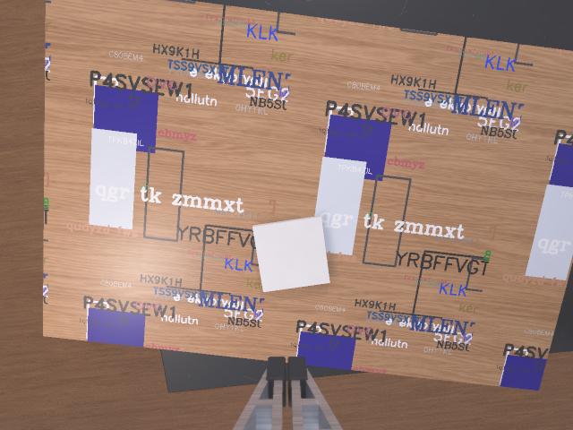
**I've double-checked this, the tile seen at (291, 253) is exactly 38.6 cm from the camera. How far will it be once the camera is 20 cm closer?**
That would be 18.6 cm.

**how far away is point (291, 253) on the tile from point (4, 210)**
The distance from point (291, 253) on the tile to point (4, 210) is 131 cm.

